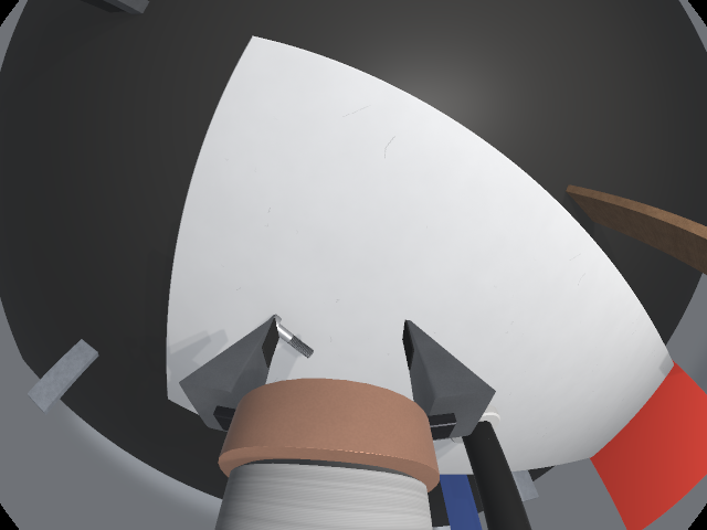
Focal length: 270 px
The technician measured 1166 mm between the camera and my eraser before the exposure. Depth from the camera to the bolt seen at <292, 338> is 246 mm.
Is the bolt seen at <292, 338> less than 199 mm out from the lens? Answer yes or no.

No

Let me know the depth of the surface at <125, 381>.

The distance between the lens and the surface at <125, 381> is 1391 mm.

